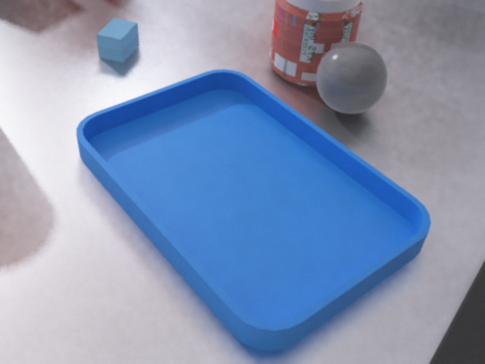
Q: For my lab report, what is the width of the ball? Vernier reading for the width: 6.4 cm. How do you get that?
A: Real span = 6.4 cm (given)
There's nothing to calculate: the width is 6.4 cm.
